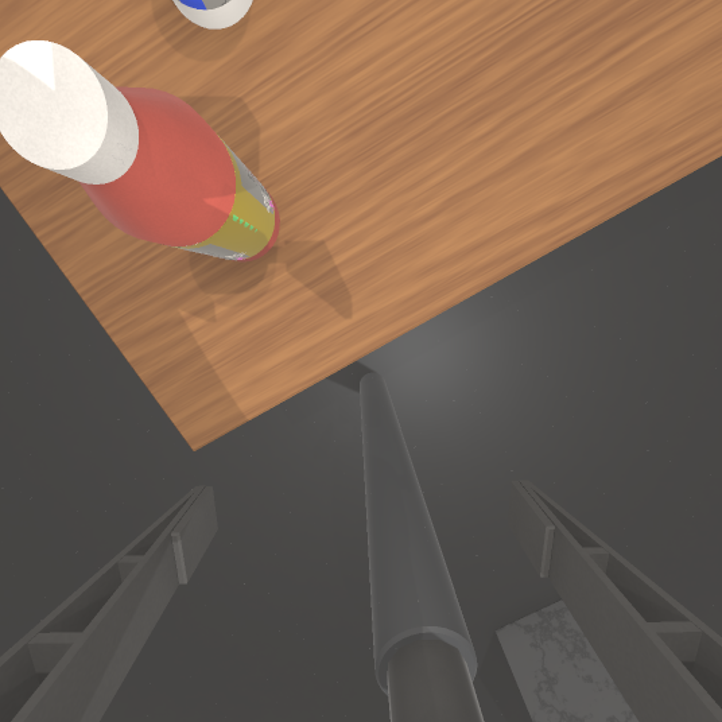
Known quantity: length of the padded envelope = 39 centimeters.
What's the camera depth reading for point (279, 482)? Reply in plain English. Somewhere near 122 centimeters.
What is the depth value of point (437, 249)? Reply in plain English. 24 centimeters from the camera.
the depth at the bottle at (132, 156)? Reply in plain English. It's 10 centimeters away.
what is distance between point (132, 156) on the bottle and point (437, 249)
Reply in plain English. I get 19 centimeters.
